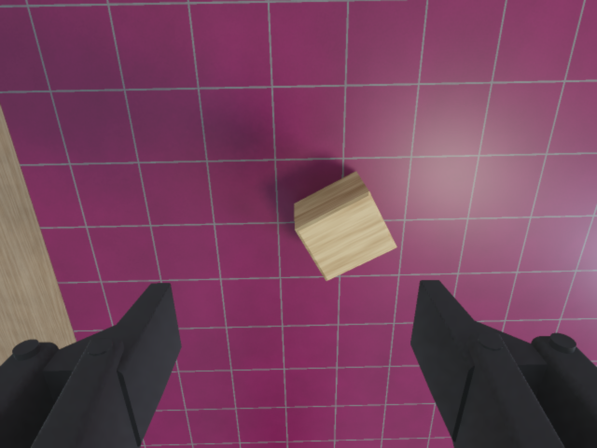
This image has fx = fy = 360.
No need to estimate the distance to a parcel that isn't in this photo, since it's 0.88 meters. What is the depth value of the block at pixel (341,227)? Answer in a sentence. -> The range from the camera to the block at pixel (341,227) is 0.17 meters.
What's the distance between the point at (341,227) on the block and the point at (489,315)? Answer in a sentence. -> Measured in 3D, the distance from the point at (341,227) on the block to the point at (489,315) is 0.139 meters.
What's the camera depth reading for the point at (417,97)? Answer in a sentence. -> The range from the camera to the point at (417,97) is 0.185 meters.
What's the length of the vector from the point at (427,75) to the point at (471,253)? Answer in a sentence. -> As the crow flies, the point at (427,75) to the point at (471,253) is 0.108 meters.
